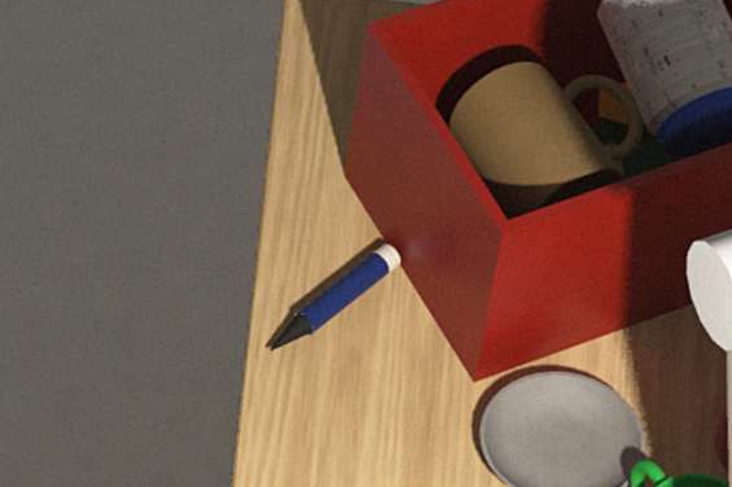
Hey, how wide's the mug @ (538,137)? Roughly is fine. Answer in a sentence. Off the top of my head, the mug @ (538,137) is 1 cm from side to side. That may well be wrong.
It's about 12 cm across.
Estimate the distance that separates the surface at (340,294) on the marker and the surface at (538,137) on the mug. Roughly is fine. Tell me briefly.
Just about 18 cm.
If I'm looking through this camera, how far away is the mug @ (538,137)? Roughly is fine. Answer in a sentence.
It's 384 cm away.
